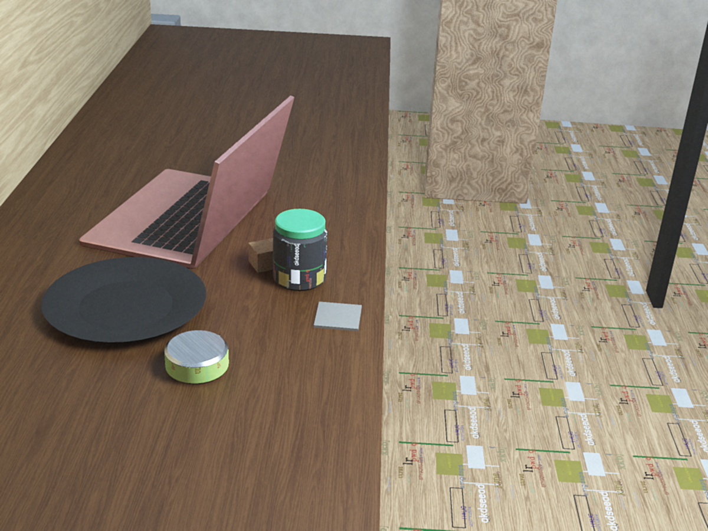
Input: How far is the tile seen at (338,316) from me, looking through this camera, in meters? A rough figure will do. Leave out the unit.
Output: 1.4
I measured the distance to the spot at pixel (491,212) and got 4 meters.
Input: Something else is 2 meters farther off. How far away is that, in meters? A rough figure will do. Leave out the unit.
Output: 6
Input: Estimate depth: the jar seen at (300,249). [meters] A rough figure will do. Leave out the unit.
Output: 1.6
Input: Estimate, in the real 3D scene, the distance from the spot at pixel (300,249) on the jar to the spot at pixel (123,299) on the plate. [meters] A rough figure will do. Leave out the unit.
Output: 0.3
